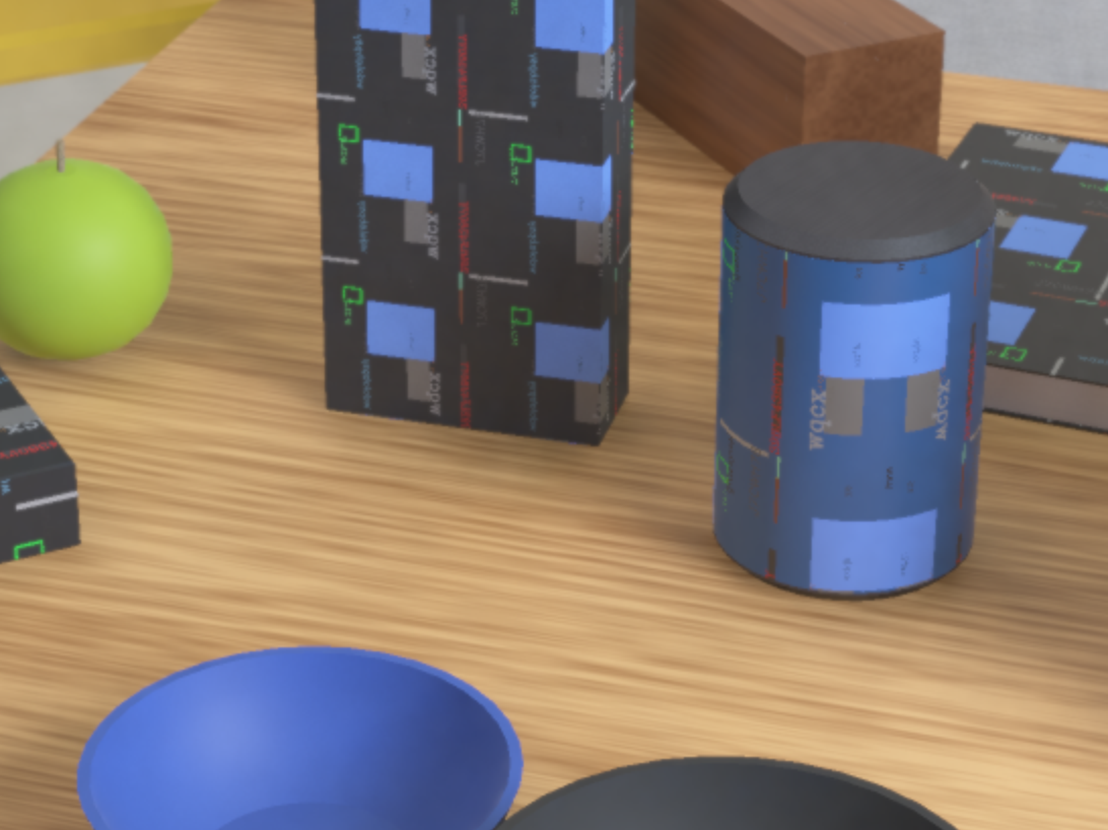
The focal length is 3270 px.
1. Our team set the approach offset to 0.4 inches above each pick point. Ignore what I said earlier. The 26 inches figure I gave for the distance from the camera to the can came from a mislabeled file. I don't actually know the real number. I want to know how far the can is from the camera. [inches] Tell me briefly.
The can sits 34.2 inches from the camera.
